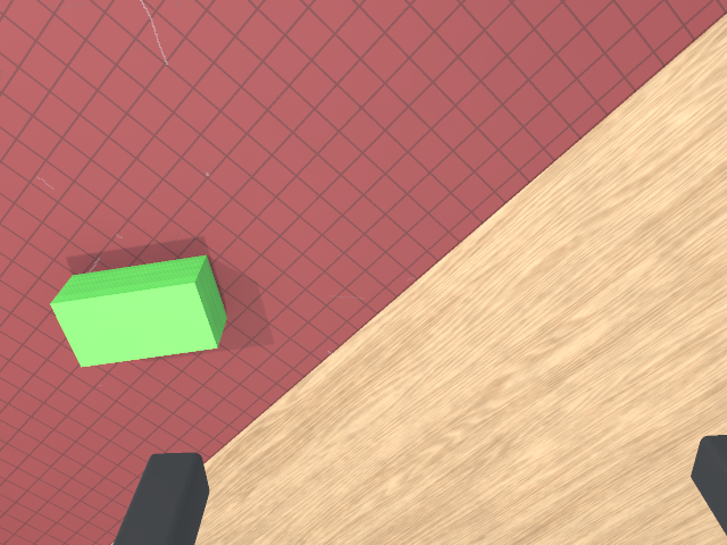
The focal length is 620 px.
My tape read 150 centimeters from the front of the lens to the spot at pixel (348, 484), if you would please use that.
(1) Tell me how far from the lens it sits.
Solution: The spot at pixel (348, 484) sits 150 centimeters from the camera.
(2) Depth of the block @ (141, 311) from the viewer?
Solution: The block @ (141, 311) sits 27.3 centimeters from the camera.
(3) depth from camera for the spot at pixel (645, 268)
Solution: The range from the camera to the spot at pixel (645, 268) is 120.5 centimeters.
